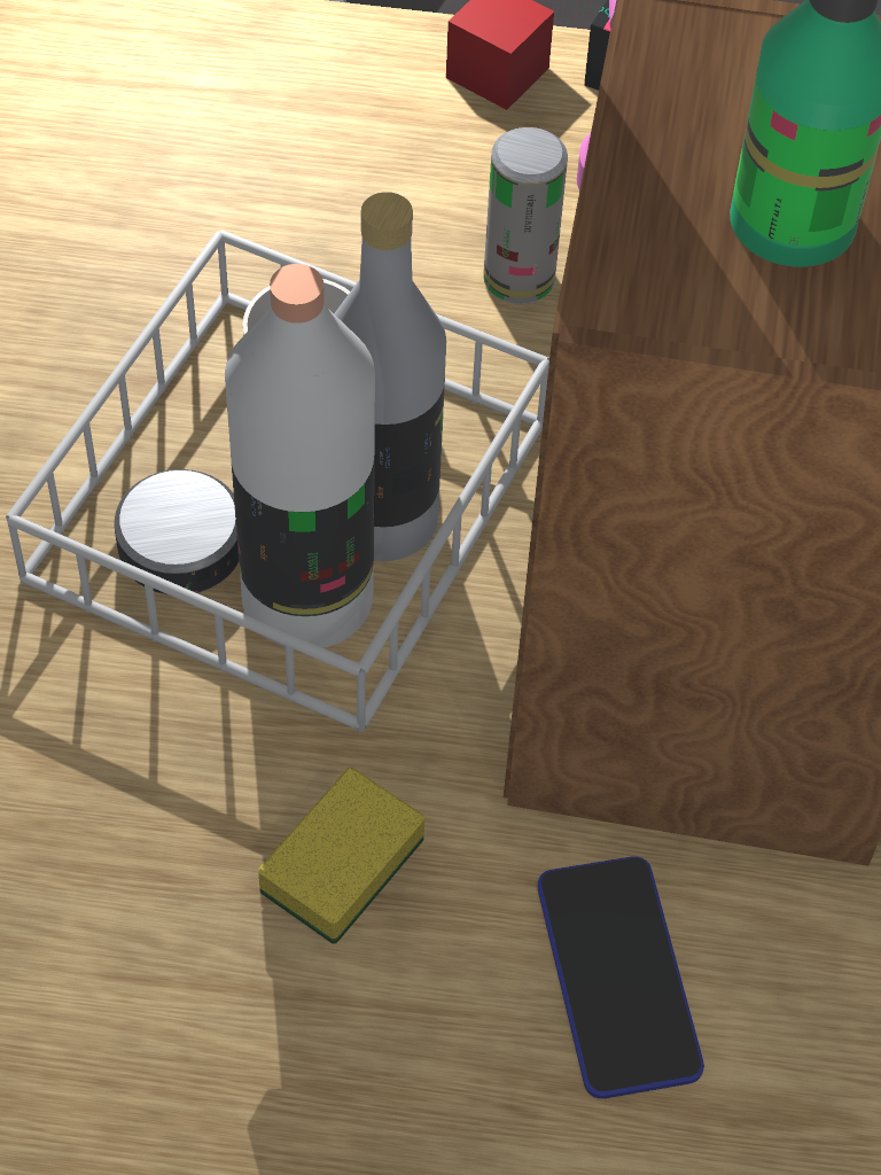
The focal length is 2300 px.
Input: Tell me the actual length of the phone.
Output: 0.5ft.
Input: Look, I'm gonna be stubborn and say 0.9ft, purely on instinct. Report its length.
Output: 0.5ft.
